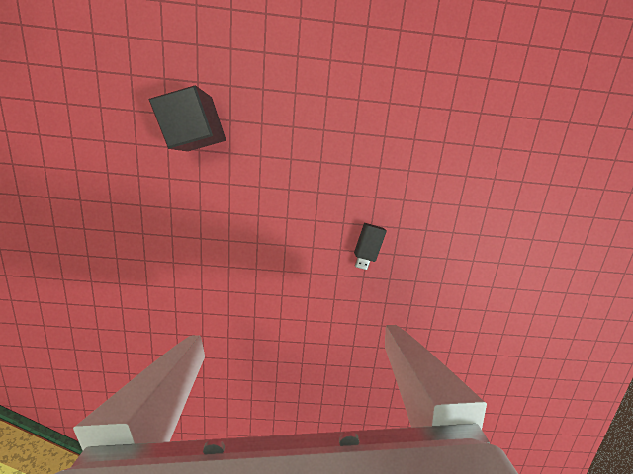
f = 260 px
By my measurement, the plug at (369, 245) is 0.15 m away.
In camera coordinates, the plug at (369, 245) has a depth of 0.15 m.
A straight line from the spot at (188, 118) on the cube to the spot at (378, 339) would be 0.168 m long.
